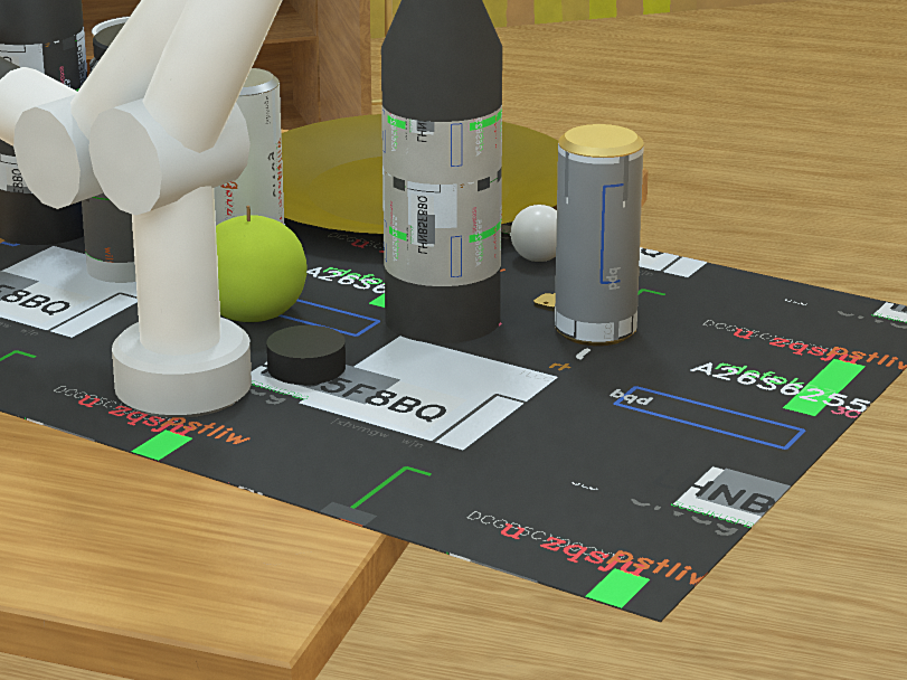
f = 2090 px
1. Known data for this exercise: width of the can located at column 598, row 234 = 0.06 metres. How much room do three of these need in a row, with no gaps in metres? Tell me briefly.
That comes to 0.18 metres.
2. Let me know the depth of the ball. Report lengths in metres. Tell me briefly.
The depth of the ball is 1.65 metres.
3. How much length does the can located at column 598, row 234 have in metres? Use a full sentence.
The true length of the can located at column 598, row 234, not its pixel size, is 0.16 metres.
